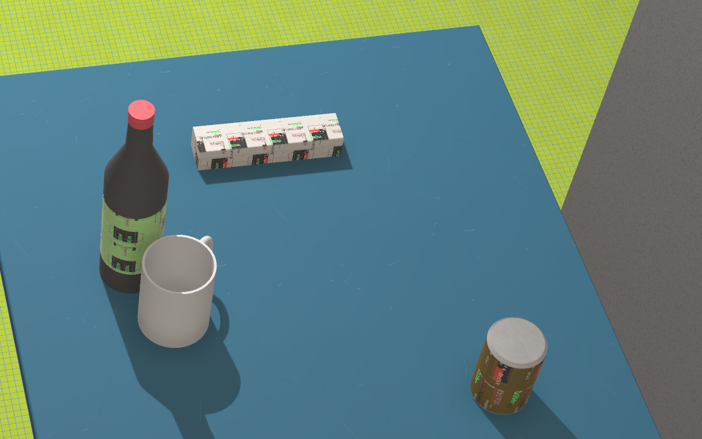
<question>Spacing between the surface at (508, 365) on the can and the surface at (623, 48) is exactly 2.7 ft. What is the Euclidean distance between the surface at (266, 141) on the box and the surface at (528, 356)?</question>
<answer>approx. 1.6 ft</answer>
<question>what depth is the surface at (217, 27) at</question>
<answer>approx. 11 ft</answer>
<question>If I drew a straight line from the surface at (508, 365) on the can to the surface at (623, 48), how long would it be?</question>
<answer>2.7 ft</answer>
